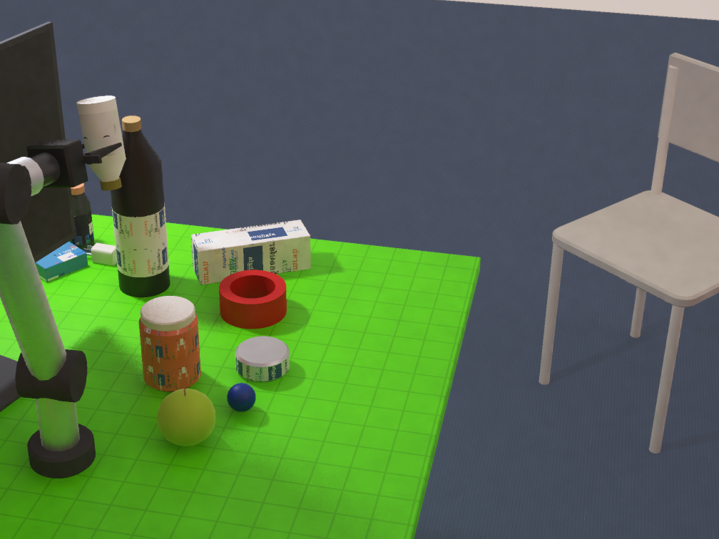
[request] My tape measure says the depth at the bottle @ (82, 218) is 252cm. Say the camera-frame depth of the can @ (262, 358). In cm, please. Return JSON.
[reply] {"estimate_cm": 216}
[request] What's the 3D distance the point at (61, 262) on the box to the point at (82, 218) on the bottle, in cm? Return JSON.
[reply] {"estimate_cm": 11}
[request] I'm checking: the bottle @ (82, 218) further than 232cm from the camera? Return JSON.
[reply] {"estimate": true}
